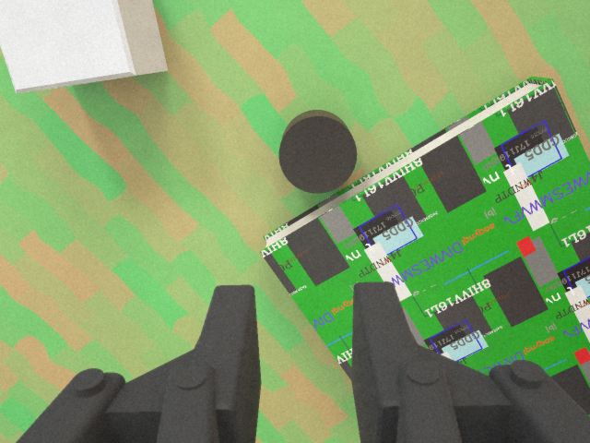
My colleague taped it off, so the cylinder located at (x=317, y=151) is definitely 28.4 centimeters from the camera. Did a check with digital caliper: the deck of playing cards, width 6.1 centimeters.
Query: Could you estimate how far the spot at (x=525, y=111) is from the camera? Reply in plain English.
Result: In camera coordinates, the spot at (x=525, y=111) has a depth of 27.8 centimeters.
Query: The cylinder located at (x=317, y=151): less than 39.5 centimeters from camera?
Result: yes
